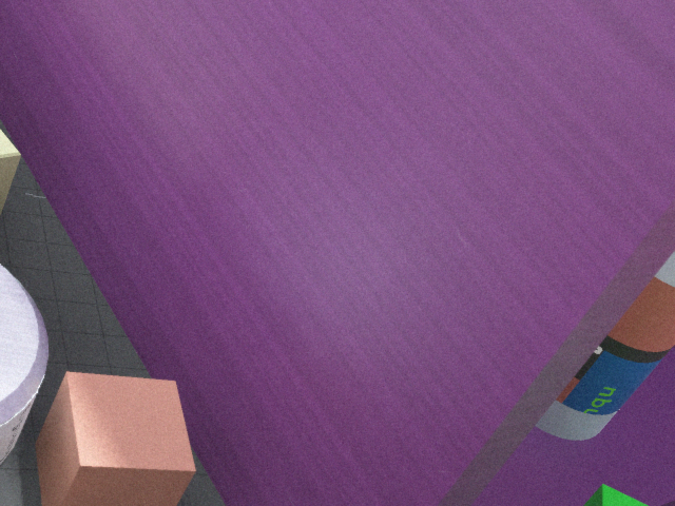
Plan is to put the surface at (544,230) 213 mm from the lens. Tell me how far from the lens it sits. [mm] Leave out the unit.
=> 272
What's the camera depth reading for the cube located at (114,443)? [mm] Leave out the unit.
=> 332
